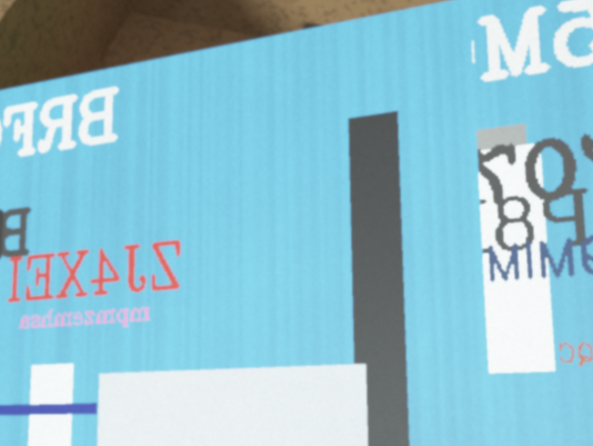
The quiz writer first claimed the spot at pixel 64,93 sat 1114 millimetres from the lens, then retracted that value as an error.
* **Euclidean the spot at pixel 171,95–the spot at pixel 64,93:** 26 millimetres
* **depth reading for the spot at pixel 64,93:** 224 millimetres
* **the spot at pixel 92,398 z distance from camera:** 208 millimetres
